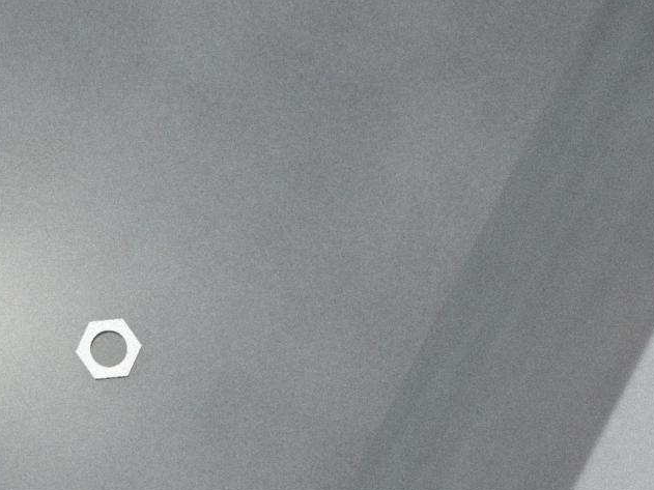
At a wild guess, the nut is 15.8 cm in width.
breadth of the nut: 1.1 cm
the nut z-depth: 30.6 cm
